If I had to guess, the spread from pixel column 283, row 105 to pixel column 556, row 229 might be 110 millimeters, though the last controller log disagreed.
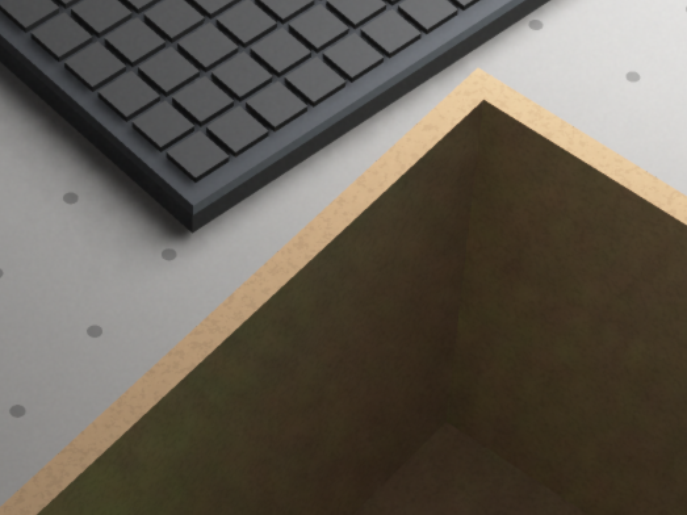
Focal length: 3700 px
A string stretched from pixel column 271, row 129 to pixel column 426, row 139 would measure 215 millimeters.
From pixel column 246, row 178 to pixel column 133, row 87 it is 57 millimeters.
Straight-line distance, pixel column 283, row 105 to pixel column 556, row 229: 209 millimeters.
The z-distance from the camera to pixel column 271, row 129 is 1351 millimeters.
